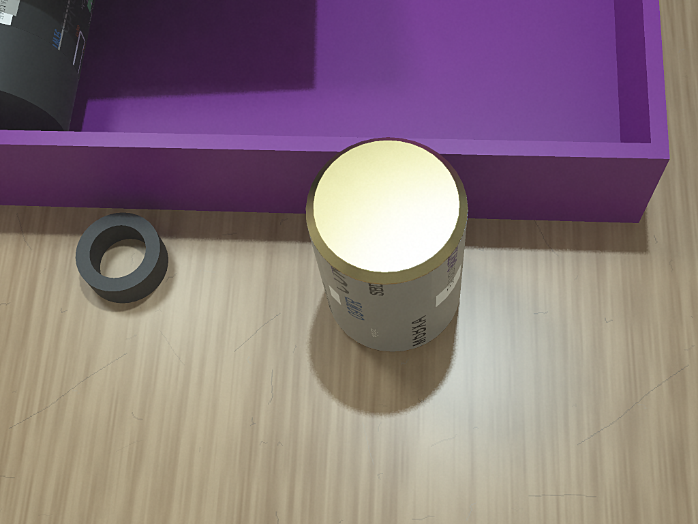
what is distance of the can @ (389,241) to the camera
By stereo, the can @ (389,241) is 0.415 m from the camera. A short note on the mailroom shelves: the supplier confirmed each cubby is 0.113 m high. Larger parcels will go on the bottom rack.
0.415 m
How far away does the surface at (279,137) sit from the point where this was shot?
0.478 m
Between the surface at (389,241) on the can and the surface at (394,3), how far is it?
0.23 m
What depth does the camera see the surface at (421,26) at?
0.582 m
